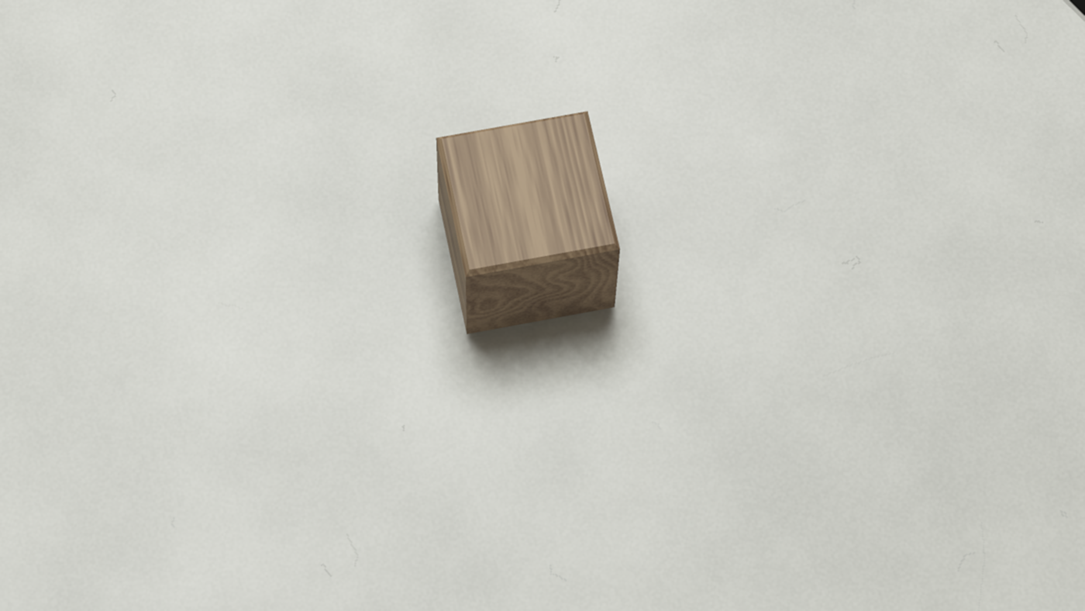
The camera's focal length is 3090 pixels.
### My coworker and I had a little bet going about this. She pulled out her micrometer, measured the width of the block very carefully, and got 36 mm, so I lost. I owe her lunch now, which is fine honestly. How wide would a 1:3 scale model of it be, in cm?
1.2 cm

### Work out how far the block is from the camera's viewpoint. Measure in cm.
approximately 65.3 cm

